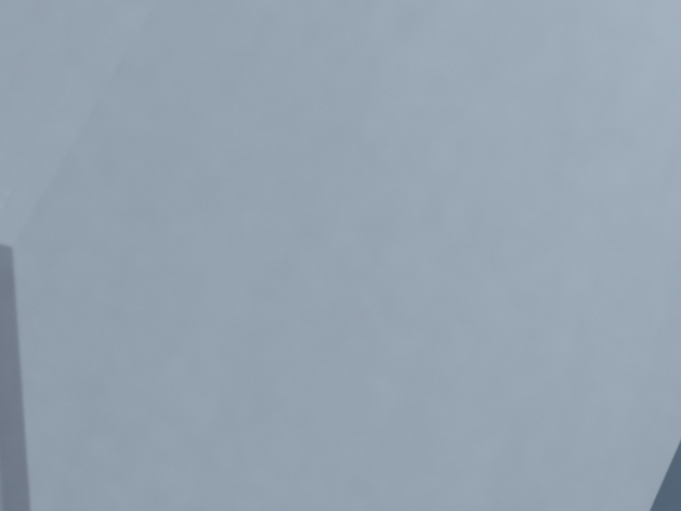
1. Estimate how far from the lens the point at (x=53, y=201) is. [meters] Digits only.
0.496
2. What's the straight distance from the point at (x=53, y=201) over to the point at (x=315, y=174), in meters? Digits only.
0.111
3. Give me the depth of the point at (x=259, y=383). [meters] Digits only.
0.608
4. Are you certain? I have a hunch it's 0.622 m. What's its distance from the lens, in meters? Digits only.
0.608
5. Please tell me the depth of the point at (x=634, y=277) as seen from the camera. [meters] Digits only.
0.863
